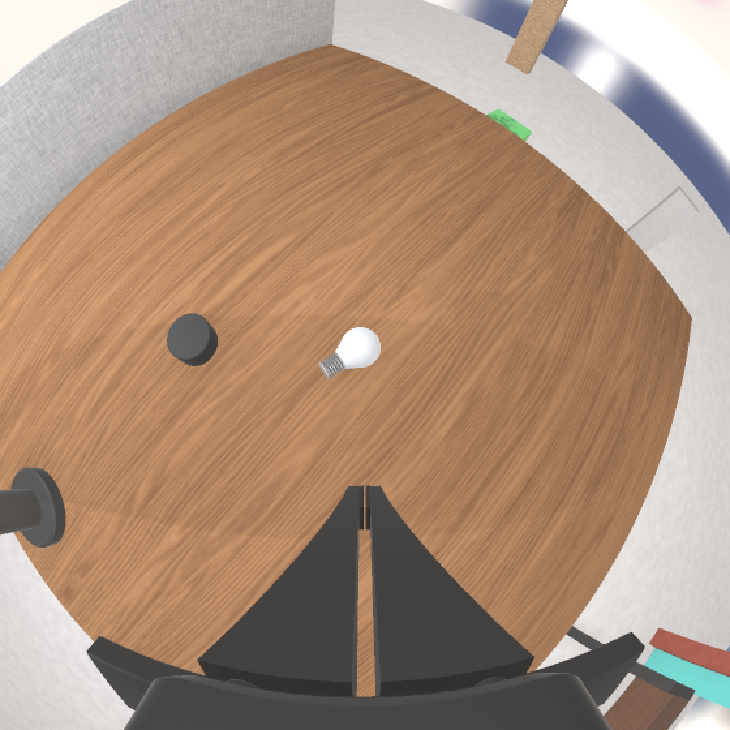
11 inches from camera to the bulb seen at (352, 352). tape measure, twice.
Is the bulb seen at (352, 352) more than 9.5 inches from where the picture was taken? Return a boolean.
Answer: True
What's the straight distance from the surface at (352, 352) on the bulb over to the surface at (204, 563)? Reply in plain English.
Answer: Straight-line distance, the surface at (352, 352) on the bulb to the surface at (204, 563): 9.8 inches.
